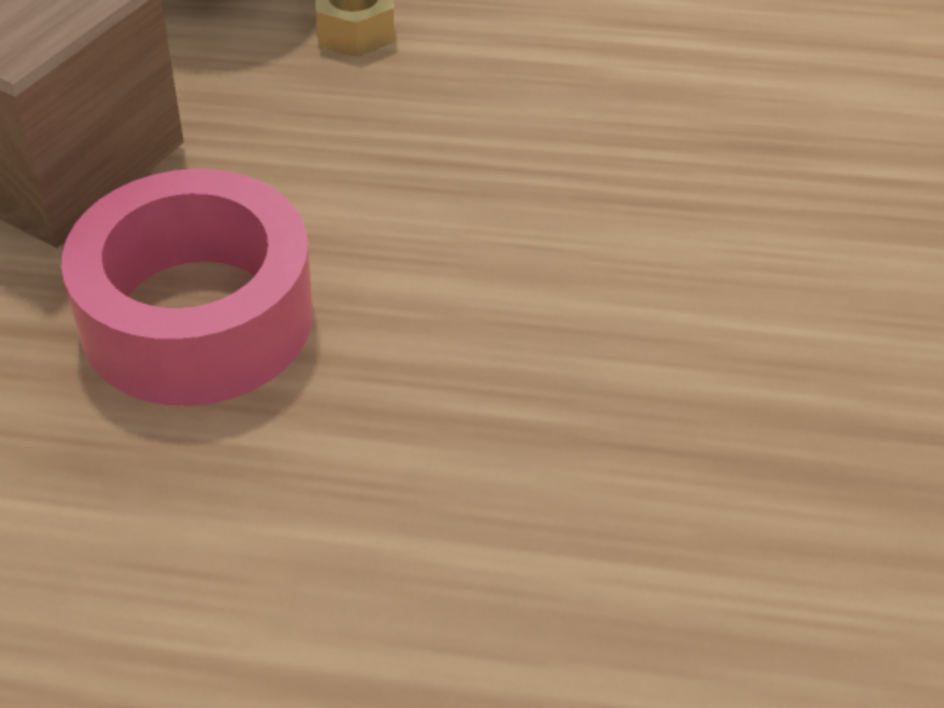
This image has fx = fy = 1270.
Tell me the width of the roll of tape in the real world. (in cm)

4.5 centimetres

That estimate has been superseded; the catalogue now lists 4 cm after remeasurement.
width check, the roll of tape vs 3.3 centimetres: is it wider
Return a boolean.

true

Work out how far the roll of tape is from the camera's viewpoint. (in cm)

20.2 centimetres

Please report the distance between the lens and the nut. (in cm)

27.4 centimetres

